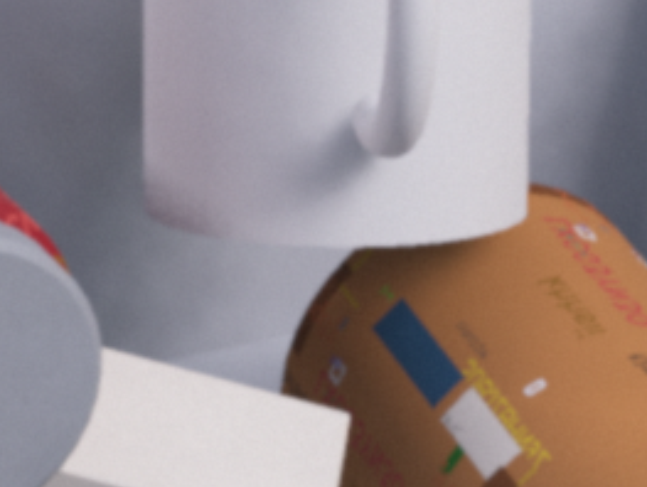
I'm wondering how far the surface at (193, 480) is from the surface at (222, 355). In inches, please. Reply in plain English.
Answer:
Straight-line distance, the surface at (222, 355) to the surface at (193, 480): 7.5 inches.
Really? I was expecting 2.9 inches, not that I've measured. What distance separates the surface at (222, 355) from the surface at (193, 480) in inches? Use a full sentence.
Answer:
The vector from the surface at (222, 355) to the surface at (193, 480) has a length of 7.5 inches.
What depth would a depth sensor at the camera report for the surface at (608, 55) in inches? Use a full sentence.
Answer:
The distance from the camera to the surface at (608, 55) is 39.8 inches.
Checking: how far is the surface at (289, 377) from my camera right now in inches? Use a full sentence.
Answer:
The distance between the lens and the surface at (289, 377) is 36.3 inches.
